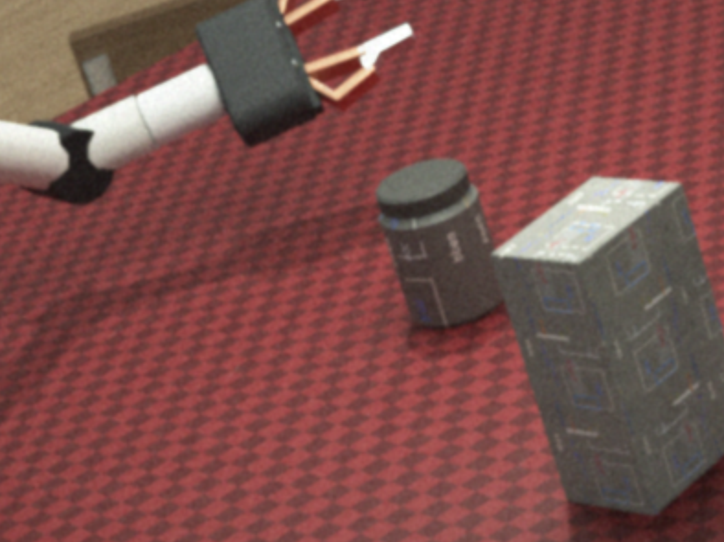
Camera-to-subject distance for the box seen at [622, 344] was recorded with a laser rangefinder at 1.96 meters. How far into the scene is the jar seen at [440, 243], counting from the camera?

2.32 meters

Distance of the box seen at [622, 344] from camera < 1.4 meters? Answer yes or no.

no

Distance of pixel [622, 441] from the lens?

1.98 meters

